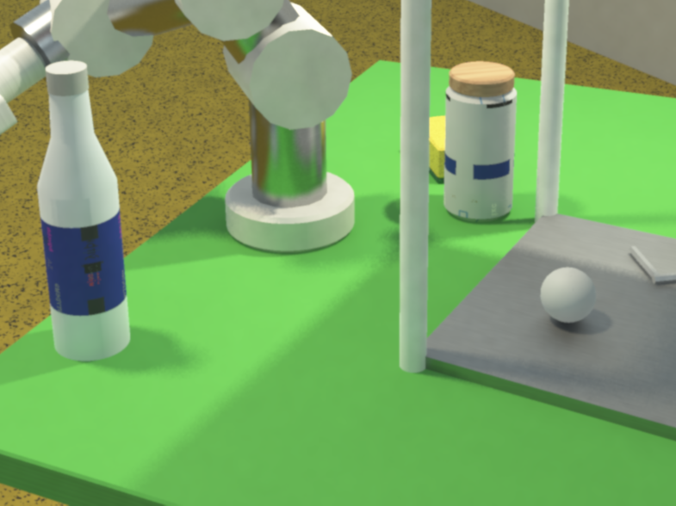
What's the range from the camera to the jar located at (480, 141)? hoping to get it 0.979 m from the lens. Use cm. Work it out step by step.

Real size ≈ 6.3 cm
Edge pixels: (445, 141), (514, 142)
Apparent size = √((514 - 445)² + (142 - 141)²) = 69 px
Focal length ≈ 1280 px
Depth = focal length · real size / apparent size = 1280 · 6.3 / 69 = 116.9 cm
